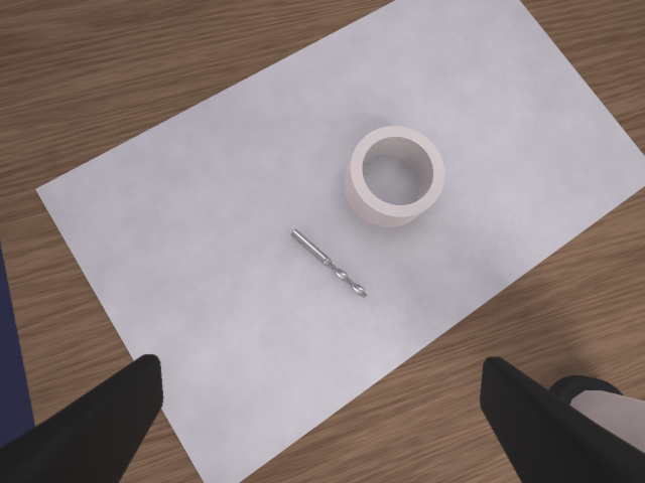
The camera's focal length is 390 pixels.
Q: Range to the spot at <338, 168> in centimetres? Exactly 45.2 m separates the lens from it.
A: About 45.2 cm, going by the photo. Is 45.2 m a typo?
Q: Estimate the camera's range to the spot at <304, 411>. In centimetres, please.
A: Approx. 39.8 cm
